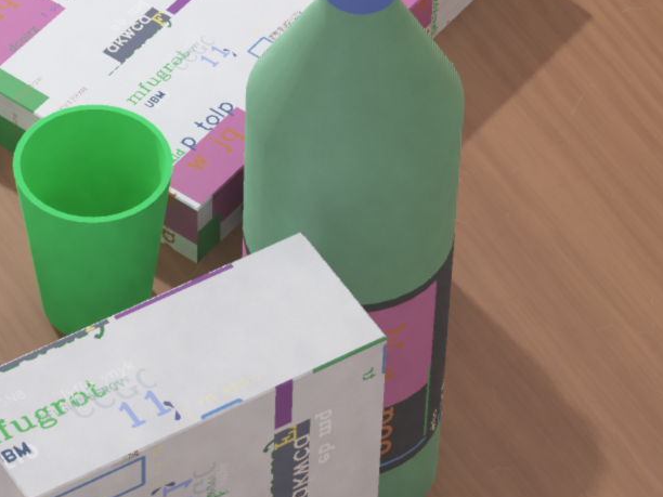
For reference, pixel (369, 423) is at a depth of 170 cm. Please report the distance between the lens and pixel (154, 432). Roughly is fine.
It's 163 cm away.
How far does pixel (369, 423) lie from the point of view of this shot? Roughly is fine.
It's 170 cm.
